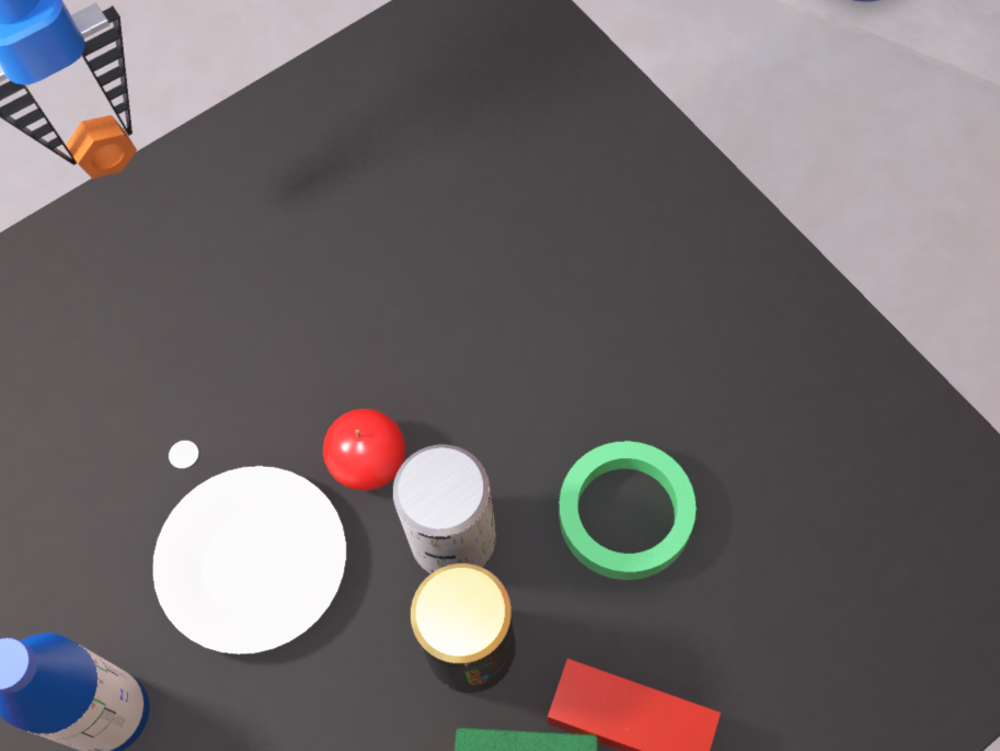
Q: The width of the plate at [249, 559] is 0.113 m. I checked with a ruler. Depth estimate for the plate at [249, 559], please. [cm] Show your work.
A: True size = 11.3 cm (from the question)
Edge pixels: (153, 560), (344, 560)
Size in the image = 344 - 153 = 191 px
Focal length ≈ 1230 px
Depth = focal length × true size / size in the image = 1230 × 11.3 / 191 = 72.8 cm
